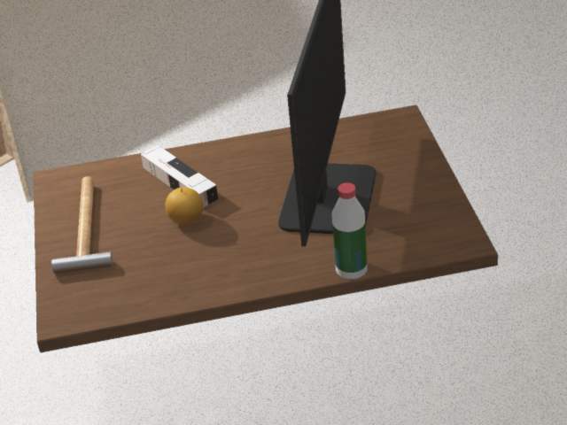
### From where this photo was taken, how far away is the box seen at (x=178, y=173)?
2.28 m

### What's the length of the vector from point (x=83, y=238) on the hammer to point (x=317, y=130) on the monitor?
0.5 m

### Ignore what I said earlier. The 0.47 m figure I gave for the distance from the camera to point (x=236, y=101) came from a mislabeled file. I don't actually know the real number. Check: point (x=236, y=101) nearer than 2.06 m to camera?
nope

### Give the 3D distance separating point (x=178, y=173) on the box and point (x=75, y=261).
0.3 m

